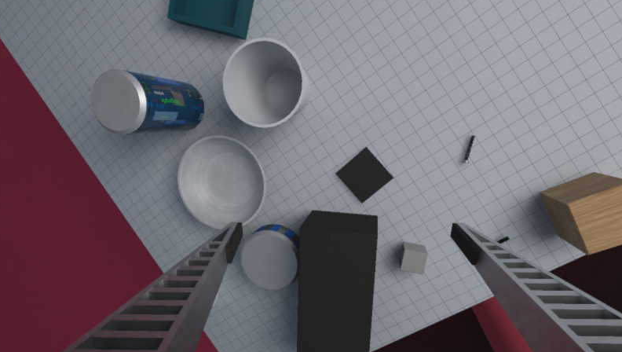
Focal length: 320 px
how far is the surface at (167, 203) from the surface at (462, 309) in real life 17.1in
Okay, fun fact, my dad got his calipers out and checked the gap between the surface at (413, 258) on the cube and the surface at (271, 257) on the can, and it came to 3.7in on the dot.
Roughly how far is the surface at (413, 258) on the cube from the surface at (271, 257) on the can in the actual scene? 3.7in
